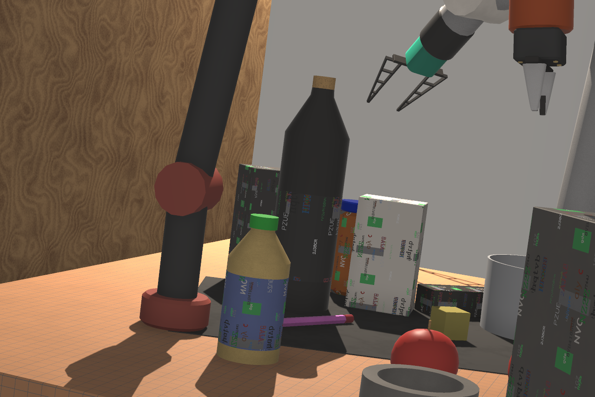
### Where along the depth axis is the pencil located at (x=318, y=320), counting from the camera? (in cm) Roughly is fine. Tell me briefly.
134 cm or so.

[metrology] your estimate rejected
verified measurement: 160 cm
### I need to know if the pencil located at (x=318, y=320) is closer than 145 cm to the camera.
No

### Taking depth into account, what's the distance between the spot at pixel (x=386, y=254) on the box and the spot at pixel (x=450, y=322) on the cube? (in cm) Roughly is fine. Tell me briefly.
Straight line: 20 cm.

